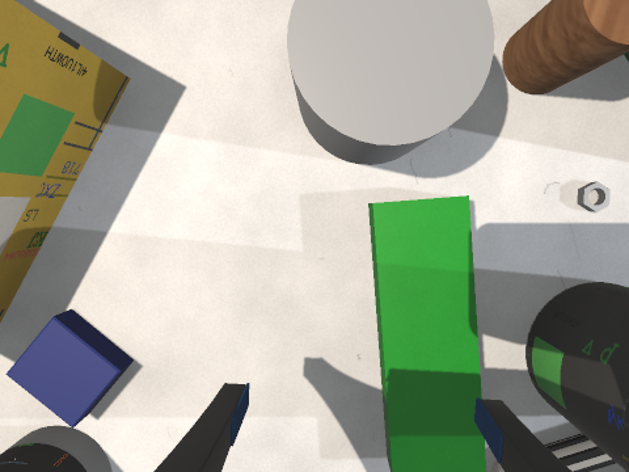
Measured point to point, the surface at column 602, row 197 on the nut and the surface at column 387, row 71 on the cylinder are 110 millimeters apart.
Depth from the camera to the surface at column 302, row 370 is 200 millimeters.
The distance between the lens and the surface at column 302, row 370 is 200 millimeters.
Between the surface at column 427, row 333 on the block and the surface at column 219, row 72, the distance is 124 millimeters.
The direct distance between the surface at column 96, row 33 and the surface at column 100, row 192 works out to 60 millimeters.
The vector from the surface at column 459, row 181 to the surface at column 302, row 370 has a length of 95 millimeters.
